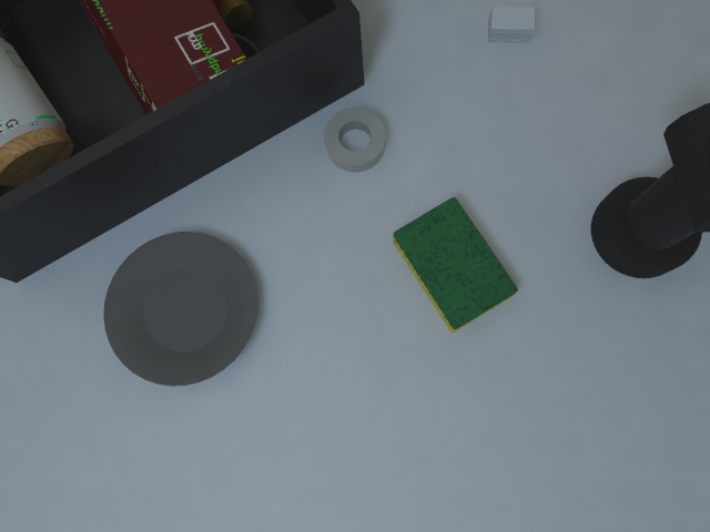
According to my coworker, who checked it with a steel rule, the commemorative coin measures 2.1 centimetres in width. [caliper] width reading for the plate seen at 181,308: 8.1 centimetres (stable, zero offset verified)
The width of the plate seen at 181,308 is 8.1 centimetres.
